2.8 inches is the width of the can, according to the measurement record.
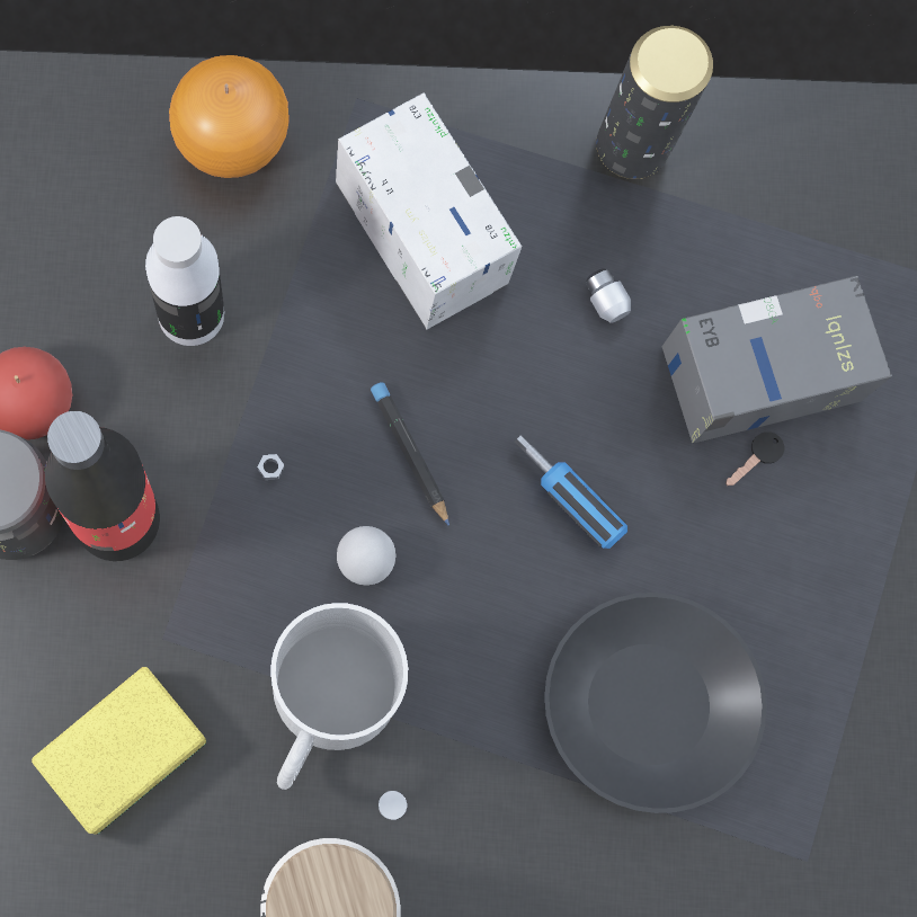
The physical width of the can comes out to 2.8 inches.
